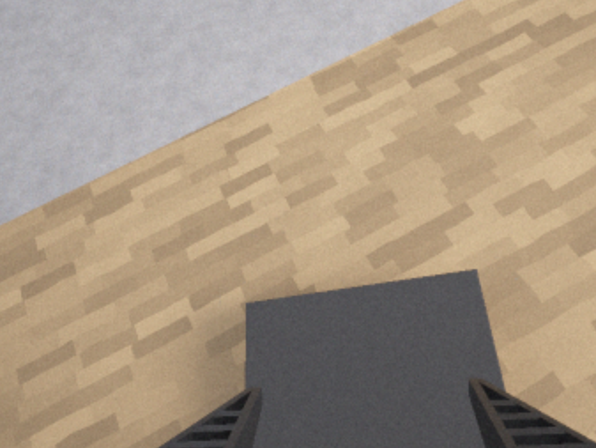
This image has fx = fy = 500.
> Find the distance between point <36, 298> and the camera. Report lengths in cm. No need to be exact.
34 cm
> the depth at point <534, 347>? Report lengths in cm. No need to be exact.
25 cm
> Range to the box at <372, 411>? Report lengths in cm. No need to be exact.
24 cm
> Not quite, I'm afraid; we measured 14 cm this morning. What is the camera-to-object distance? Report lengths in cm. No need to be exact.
14 cm
